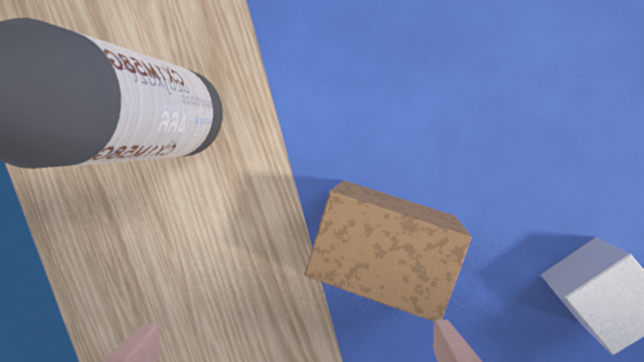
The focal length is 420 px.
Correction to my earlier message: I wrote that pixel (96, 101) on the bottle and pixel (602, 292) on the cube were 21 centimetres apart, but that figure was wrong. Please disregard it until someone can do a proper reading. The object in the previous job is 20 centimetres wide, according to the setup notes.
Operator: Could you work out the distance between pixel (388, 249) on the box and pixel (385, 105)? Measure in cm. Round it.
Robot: 9 centimetres
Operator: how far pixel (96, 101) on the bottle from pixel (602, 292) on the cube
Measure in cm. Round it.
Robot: 23 centimetres
